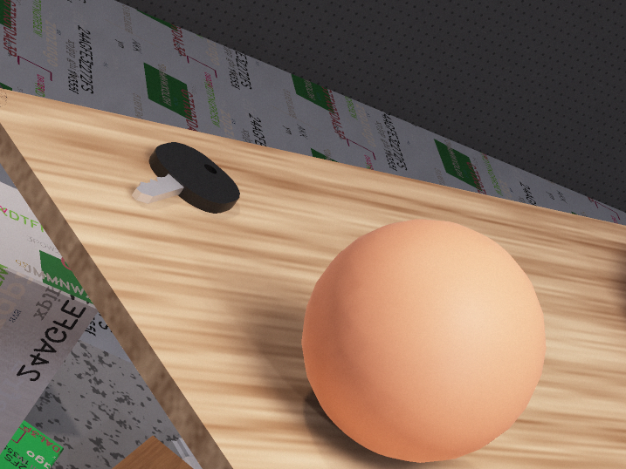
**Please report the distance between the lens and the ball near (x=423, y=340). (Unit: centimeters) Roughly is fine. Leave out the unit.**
46

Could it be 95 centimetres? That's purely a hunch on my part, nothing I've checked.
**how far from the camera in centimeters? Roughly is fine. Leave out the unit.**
46

